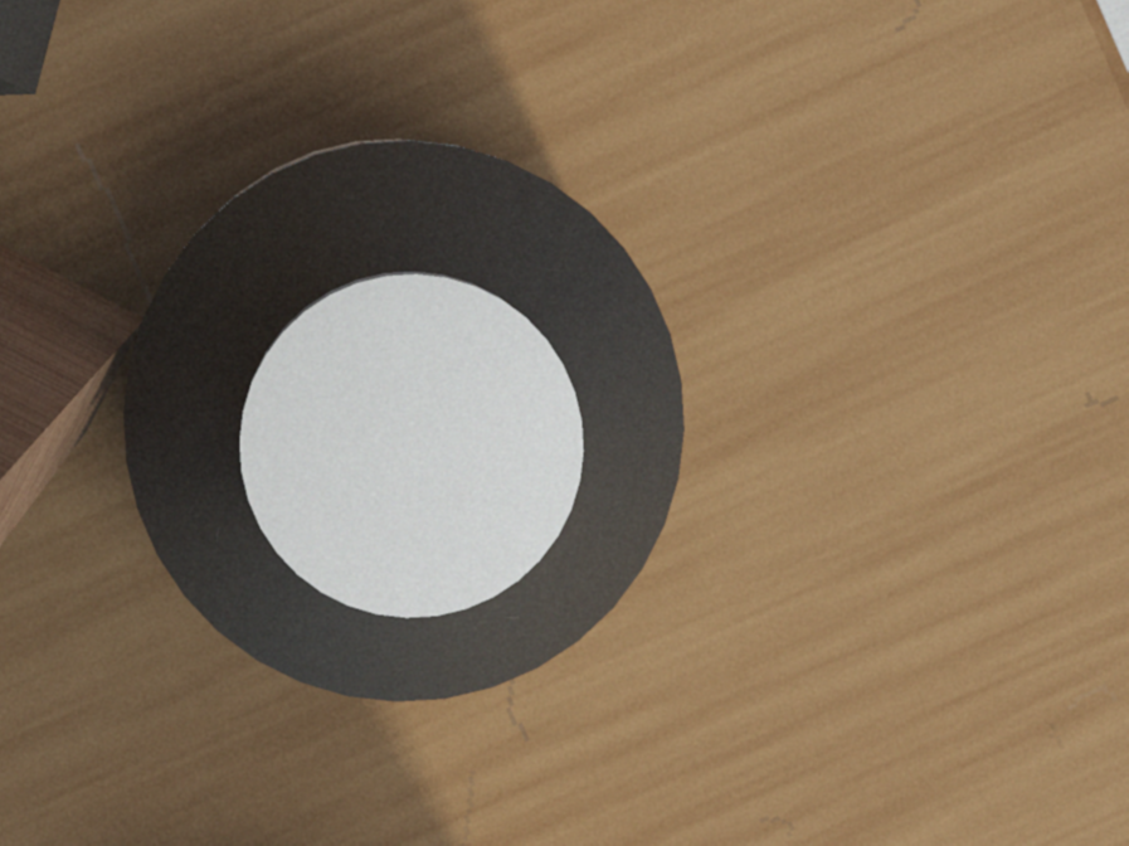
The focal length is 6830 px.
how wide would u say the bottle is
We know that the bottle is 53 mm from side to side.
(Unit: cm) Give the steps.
Real size ≈ 5.3 cm (given)
Answer: 5.3 cm
